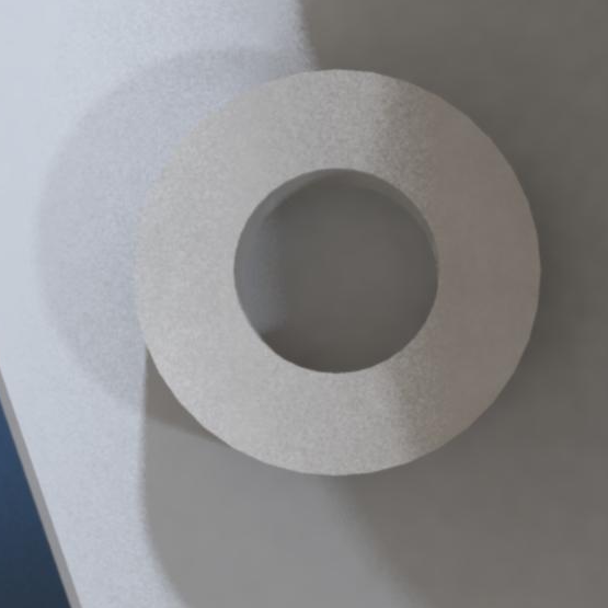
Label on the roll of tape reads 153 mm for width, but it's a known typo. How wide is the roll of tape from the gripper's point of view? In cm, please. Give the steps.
Depth ≈ 30.3 cm
Endpoints: (193, 415), (479, 129)
Apparent size = √((479 − 193)² + (415 − 129)²) = 404 px
Focal length ≈ 1960 px
Actual size = depth × apparent size / focal length = 30.3 × 404 / 1960 = 6.2 cm
